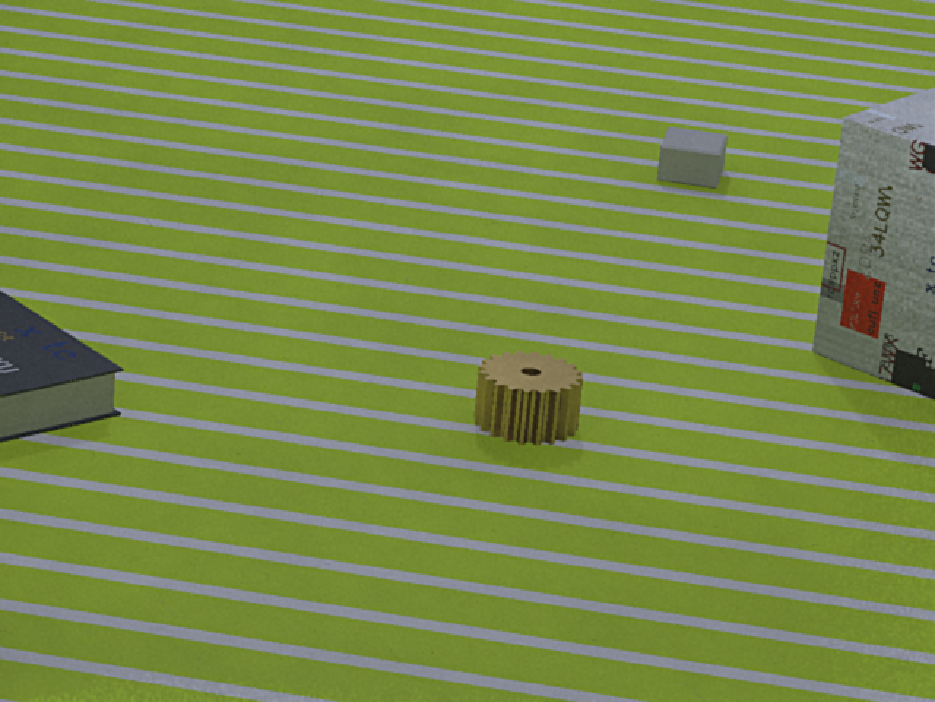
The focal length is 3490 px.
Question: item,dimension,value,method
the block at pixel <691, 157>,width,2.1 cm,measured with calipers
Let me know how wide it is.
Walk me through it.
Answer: Real size = 2.1 cm (from the question)
No estimate is needed, so the answer is 2.1 cm.
